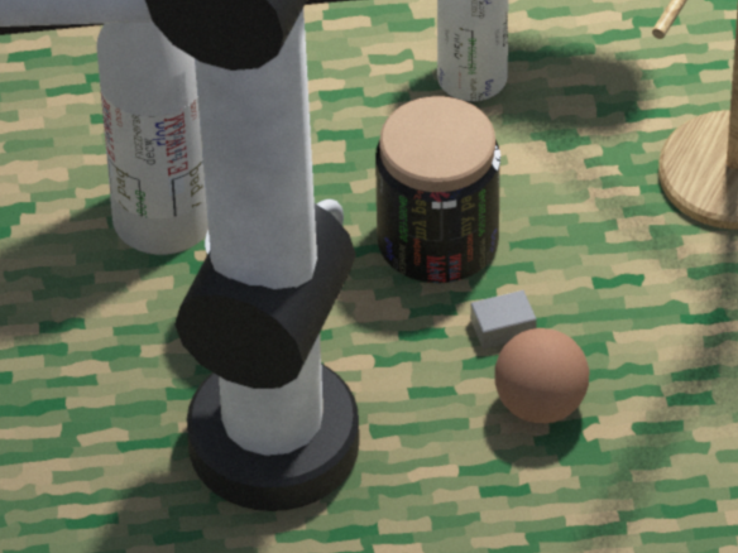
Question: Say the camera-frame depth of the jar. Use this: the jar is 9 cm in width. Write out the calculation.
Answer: Physical size ~ 9.0 cm (your figure)
Edge pixels: (375, 189), (498, 189)
Size in pixels = 498 - 375 = 123 px
Focal length ~ 4100 px
Distance from the camera = focal length * physical size / size in pixels = 4100 * 9.0 / 123 = 300.0 cm
